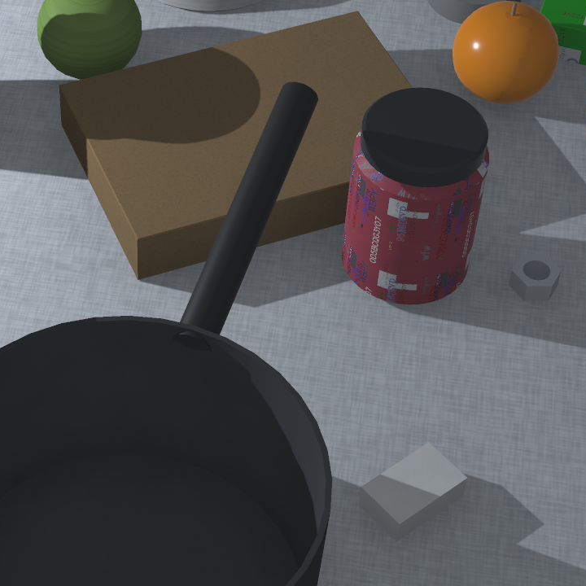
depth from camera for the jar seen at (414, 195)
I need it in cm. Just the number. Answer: 95.6
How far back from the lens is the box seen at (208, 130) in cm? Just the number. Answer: 108.3
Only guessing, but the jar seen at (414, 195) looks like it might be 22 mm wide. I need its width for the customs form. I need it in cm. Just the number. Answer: 7.5
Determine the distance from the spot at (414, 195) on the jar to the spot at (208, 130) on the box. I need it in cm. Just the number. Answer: 17.3
